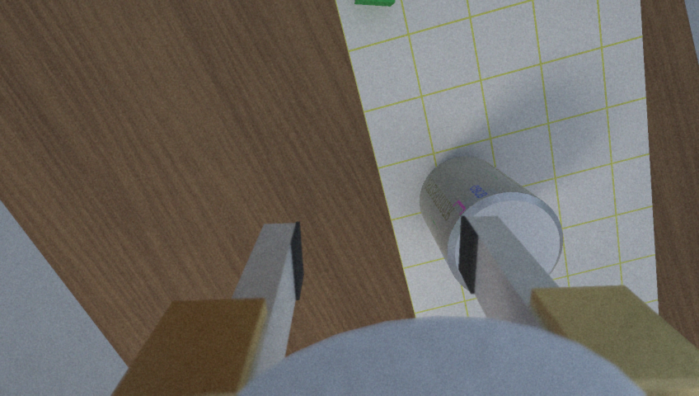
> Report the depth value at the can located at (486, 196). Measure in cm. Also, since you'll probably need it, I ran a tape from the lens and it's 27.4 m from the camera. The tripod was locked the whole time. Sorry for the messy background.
I think there's been a mix-up: it looks like 27.4 cm, not 27.4 m.
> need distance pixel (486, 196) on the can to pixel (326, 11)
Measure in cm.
18.4 cm
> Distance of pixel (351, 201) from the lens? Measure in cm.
38.4 cm
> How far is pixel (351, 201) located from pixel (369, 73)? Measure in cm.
10.7 cm
